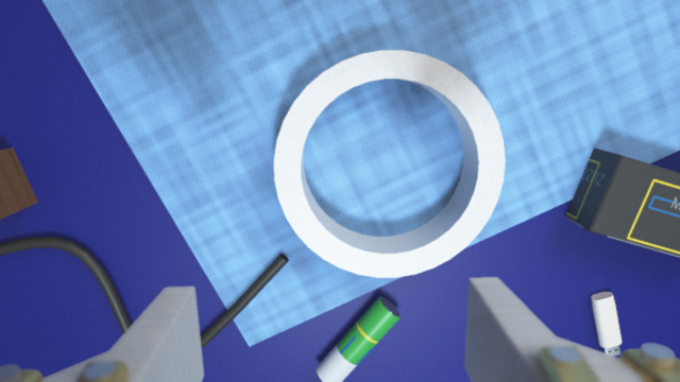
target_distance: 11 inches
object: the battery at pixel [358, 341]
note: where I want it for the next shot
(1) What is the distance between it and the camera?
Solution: 9.4 inches.
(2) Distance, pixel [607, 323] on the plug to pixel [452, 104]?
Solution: 5.5 inches.
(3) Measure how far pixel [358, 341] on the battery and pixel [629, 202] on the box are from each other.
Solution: 5.4 inches.
